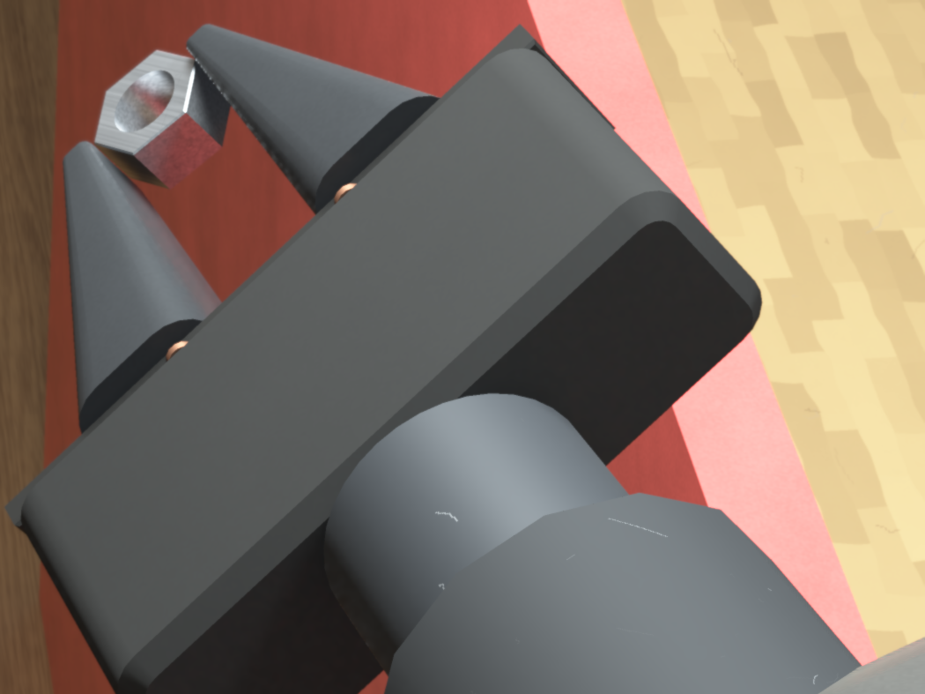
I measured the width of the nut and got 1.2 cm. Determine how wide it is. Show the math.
True size = 1.2 cm (from the question)
So the width is 1.2 cm.
